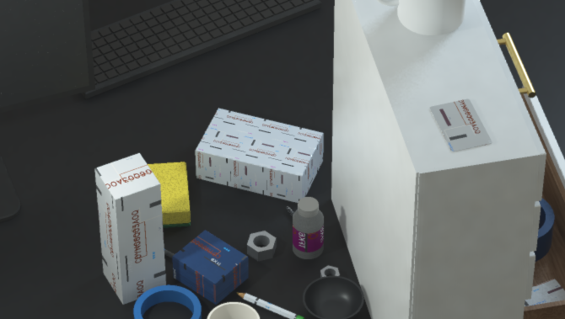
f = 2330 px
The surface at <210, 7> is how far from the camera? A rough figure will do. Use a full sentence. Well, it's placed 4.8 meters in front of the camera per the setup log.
Relative to the camera, the surface at <210, 7> sits at a depth of 4.8 meters.

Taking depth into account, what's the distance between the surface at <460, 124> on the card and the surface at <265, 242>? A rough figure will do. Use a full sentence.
The 3D distance between the surface at <460, 124> on the card and the surface at <265, 242> comes to 0.7 meters.

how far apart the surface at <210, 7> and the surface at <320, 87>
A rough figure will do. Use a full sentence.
In the real scene, the surface at <210, 7> and the surface at <320, 87> are separated by 0.3 meters, point to point.

